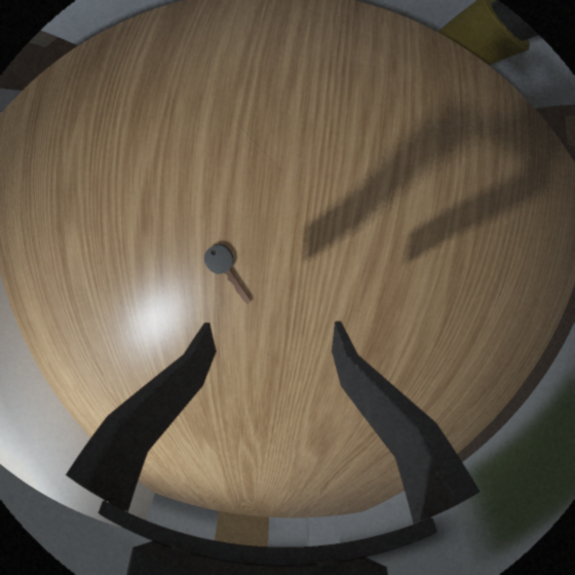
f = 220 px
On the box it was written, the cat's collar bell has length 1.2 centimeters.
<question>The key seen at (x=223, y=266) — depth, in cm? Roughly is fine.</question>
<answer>16</answer>
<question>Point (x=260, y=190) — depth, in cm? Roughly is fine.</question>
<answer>14</answer>
